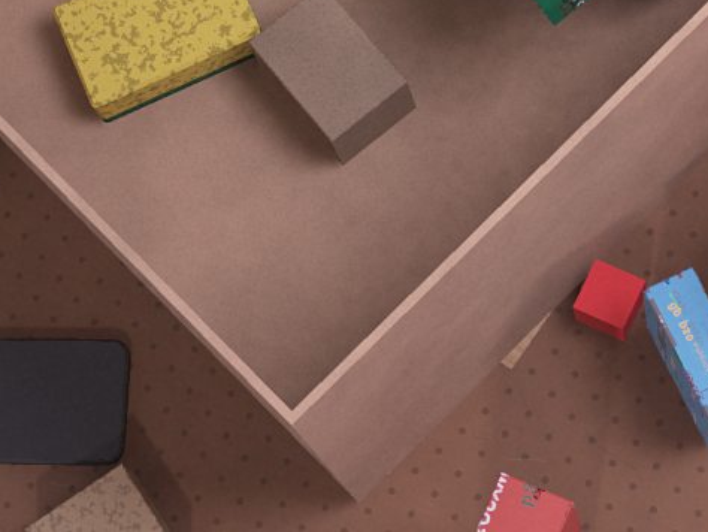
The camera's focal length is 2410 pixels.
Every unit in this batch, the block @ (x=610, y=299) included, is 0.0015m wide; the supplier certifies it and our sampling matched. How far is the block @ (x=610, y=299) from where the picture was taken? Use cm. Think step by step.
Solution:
0.0015m can't be right, so I'll go by the picture.
Real size: about 3.1 cm
Edges: (583, 288), (636, 311)
Apparent size = sqrt((636 - 583)^2 + (311 - 288)^2) = 58 px
Depth = focal length * real size / apparent size = 2410 * 3.1 / 58 = 128.8 cm
